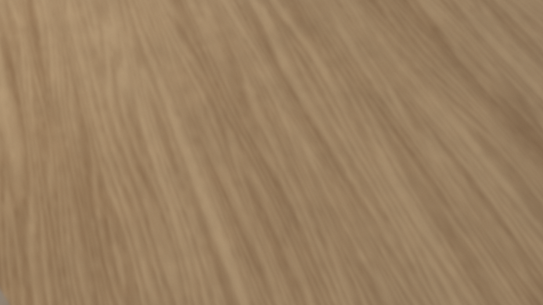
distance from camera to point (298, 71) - 860 millimeters
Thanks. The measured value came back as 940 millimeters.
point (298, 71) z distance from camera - 940 millimeters
